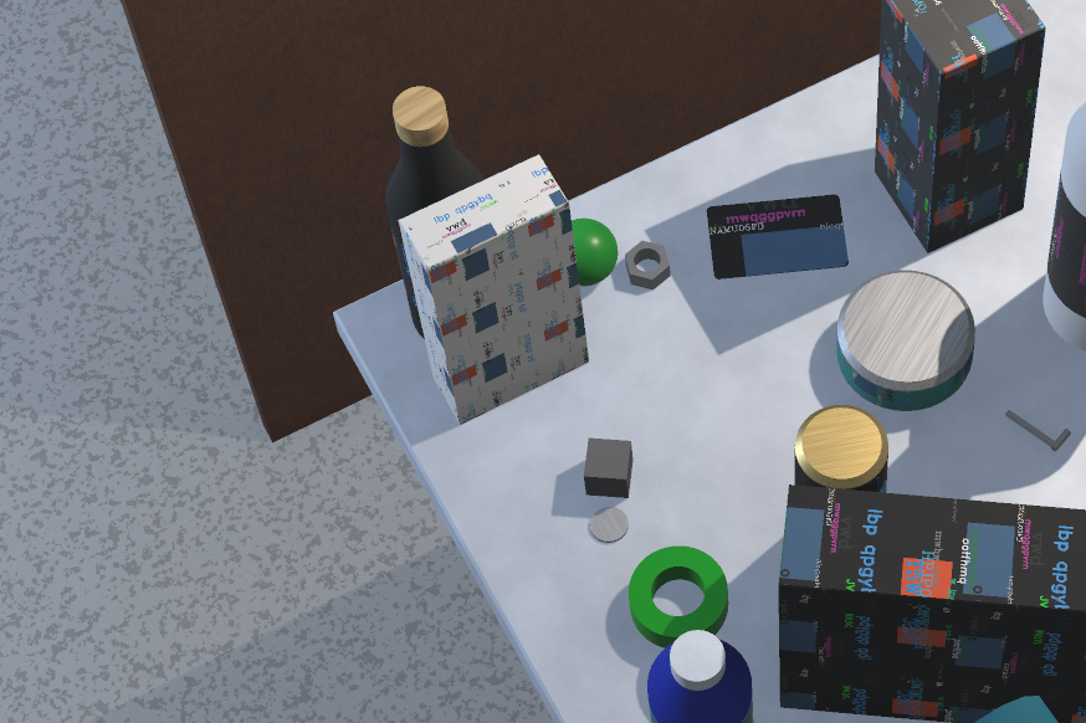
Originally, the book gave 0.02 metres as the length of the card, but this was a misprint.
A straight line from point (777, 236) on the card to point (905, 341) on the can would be 0.13 metres long.
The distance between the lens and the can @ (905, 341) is 1.83 metres.
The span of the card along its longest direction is 0.09 metres.
